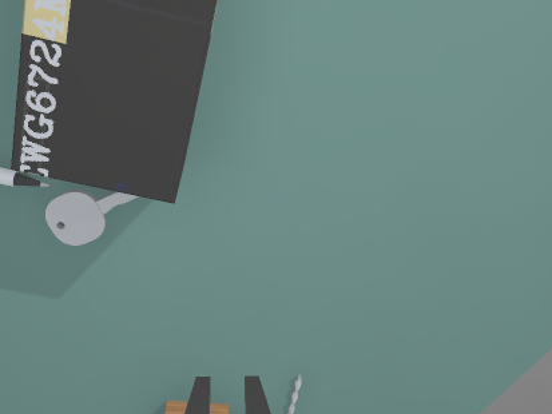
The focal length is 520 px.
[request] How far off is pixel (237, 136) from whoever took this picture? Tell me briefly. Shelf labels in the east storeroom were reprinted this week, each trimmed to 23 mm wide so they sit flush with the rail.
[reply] Along the camera's viewing axis, pixel (237, 136) is 248 mm out.
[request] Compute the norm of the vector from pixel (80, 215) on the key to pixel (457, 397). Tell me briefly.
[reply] Straight-line distance, pixel (80, 215) on the key to pixel (457, 397): 243 mm.
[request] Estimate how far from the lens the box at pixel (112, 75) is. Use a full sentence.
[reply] The distance between the lens and the box at pixel (112, 75) is 186 mm.
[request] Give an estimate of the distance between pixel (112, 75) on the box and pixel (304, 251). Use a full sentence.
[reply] Taking depth into account, pixel (112, 75) on the box and pixel (304, 251) are 135 mm apart.
